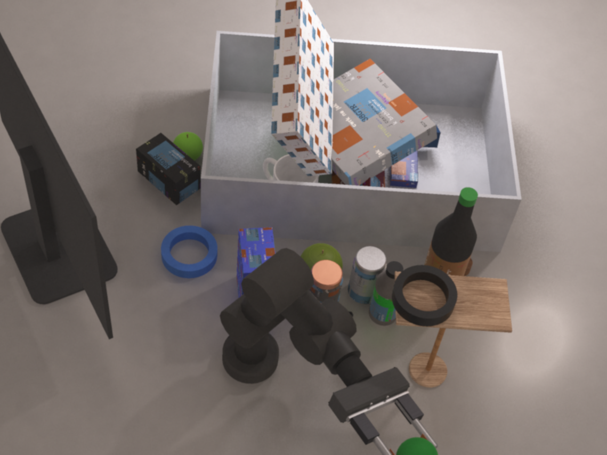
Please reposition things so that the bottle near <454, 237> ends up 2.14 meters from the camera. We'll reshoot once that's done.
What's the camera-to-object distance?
1.8 meters
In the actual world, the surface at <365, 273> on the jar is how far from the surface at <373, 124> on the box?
0.33 meters
